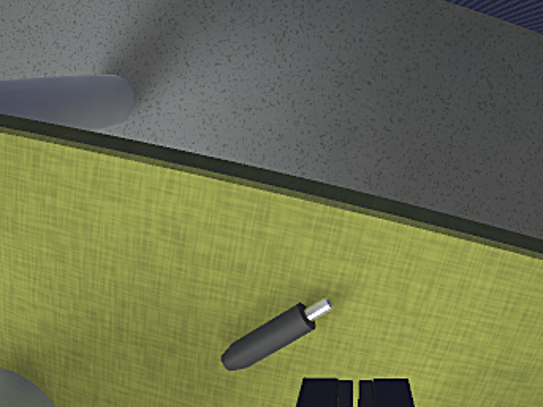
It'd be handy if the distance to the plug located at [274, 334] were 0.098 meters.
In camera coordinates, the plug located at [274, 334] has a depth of 0.181 meters.
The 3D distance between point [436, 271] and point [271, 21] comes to 0.653 meters.
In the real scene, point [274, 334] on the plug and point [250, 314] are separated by 0.016 meters, point to point.
